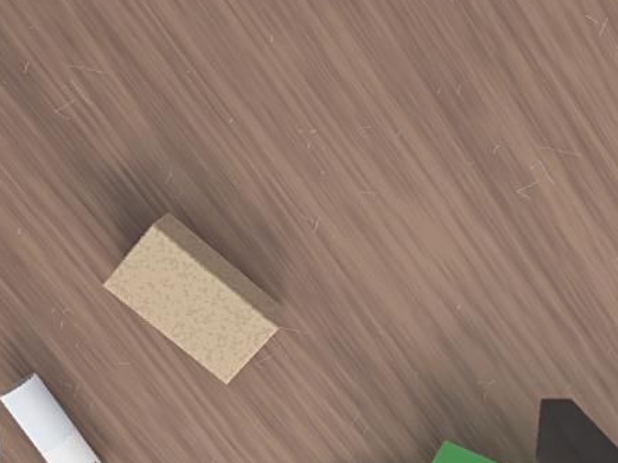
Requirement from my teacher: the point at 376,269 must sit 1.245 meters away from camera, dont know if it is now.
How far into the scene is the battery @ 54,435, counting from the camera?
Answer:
0.345 meters
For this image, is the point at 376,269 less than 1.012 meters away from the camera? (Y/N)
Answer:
Y
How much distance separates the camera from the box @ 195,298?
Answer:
0.311 meters
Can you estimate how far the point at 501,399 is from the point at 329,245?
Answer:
0.128 meters
